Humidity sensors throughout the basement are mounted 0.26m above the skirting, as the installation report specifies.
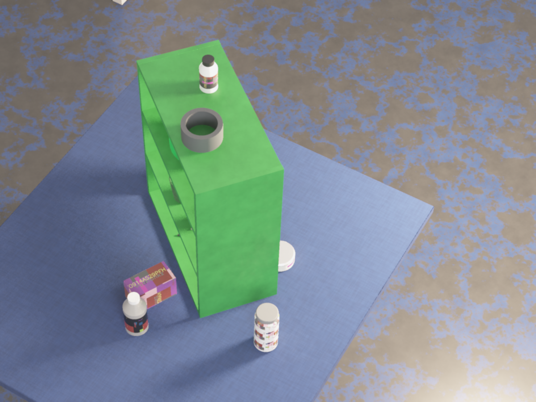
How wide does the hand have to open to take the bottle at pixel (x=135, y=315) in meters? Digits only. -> 0.06
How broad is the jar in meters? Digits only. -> 0.06
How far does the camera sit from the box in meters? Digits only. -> 3.1
